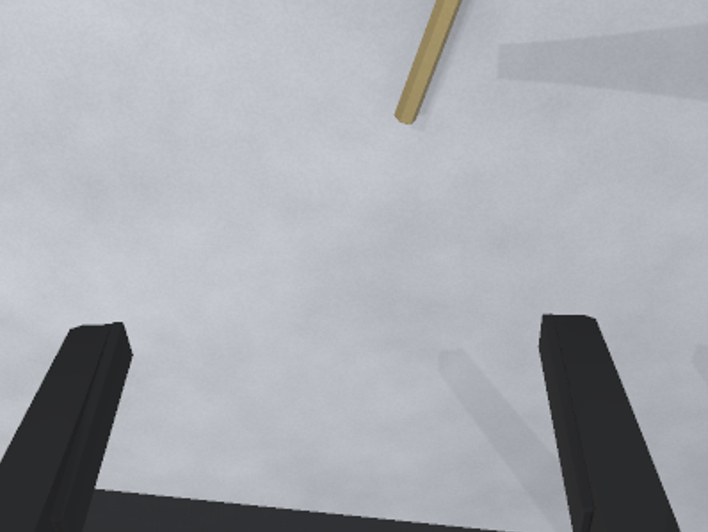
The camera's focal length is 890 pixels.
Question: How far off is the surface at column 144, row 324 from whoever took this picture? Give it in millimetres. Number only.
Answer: 267

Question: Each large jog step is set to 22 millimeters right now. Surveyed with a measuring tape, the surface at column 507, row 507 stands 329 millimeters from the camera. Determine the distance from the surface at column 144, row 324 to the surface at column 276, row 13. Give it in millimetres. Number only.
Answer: 111

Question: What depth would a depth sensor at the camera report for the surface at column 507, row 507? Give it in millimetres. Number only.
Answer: 329

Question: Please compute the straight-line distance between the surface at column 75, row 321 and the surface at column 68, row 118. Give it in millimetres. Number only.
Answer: 73

